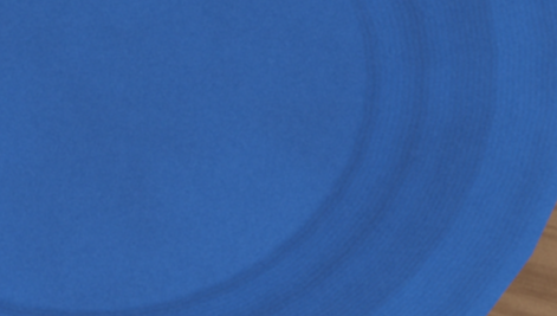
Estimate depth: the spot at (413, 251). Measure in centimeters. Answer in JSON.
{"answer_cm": 34.6}

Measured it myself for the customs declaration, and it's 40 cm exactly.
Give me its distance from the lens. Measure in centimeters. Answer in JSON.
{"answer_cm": 40}

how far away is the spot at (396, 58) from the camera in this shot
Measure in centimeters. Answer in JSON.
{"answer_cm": 43.5}

